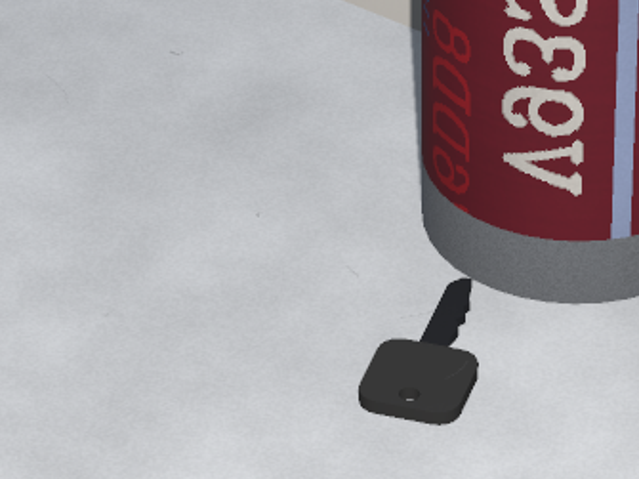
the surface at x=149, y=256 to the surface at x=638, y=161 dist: 3.9 inches.
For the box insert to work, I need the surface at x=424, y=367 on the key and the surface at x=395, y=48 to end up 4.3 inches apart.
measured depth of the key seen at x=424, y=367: 32.7 inches.
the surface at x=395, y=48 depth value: 36.3 inches.
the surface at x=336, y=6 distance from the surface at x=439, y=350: 4.8 inches.
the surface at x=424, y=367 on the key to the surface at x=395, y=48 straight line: 4.4 inches.
